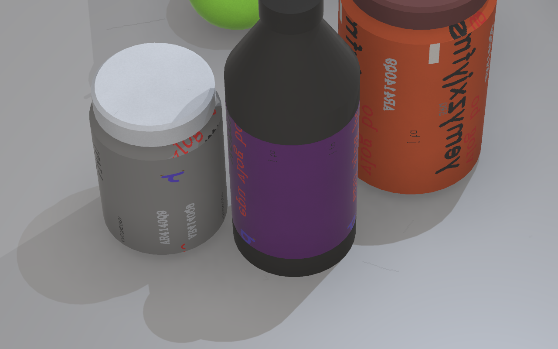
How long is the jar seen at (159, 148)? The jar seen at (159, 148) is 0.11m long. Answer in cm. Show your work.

Physical size = 11.0 cm (as stated)
So the length is 11.0 cm.
